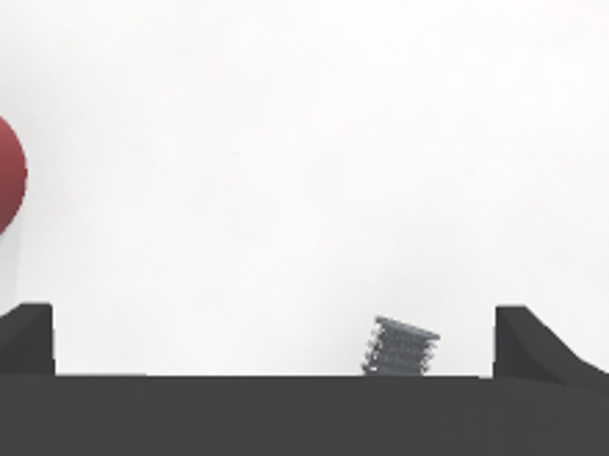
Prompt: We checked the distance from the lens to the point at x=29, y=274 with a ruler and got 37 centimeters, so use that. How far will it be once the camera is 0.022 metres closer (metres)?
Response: It works out to 0.348 metres.

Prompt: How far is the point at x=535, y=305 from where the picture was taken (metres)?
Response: 0.368 metres from the camera.

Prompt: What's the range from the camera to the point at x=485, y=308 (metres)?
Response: 0.368 metres.

